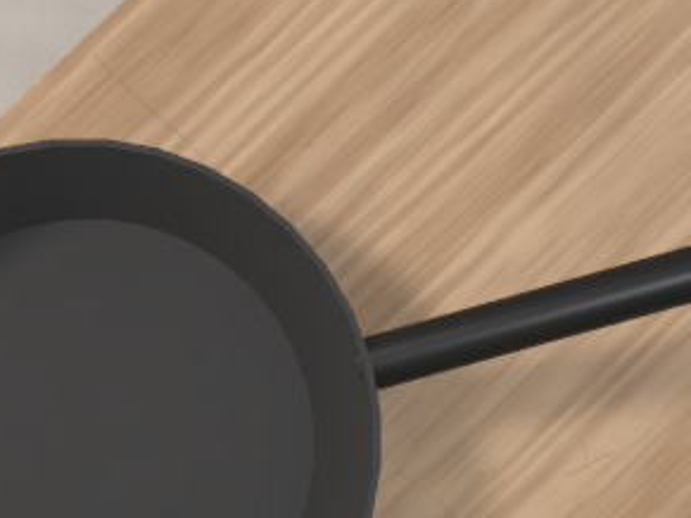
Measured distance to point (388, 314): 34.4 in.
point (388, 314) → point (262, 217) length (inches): 2.6
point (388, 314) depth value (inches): 34.4
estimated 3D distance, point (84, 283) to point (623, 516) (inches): 8.5
